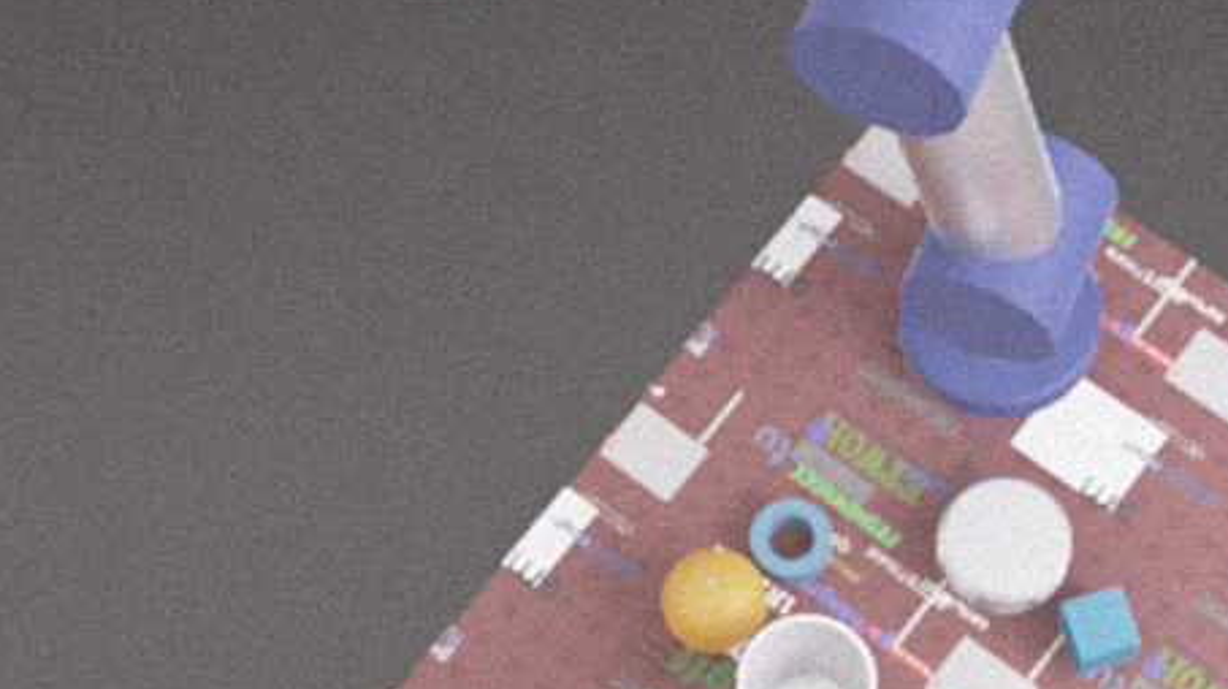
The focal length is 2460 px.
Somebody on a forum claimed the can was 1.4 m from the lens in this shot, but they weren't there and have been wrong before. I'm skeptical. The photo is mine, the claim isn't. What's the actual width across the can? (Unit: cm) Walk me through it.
Distance from the camera ≈ 157.8 cm
Endpoints: (939, 545), (1069, 545)
Apparent size = 1069 − 939 = 130 px
True size = distance from the camera × apparent size ÷ focal length = 157.8 × 130 ÷ 2460 = 8.3 cm
